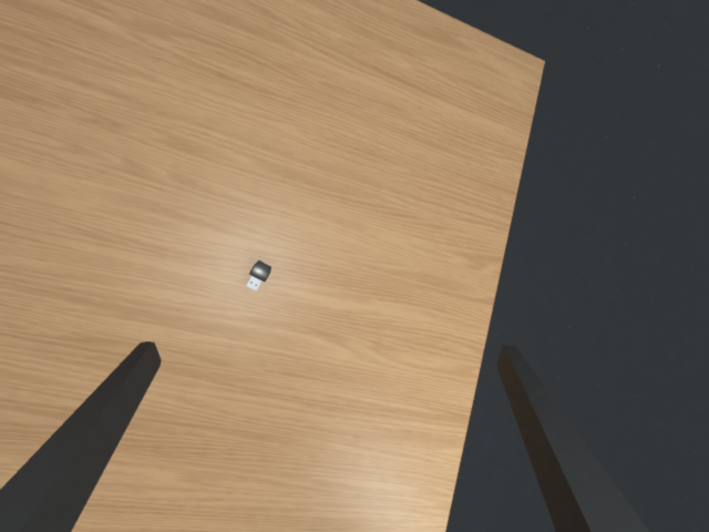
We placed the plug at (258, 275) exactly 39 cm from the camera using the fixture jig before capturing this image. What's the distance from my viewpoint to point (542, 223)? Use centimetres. 129.3 cm.
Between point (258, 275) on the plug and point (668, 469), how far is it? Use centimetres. 180.2 cm.
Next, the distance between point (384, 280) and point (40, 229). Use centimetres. 33.3 cm.
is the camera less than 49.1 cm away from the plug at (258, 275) Yes.
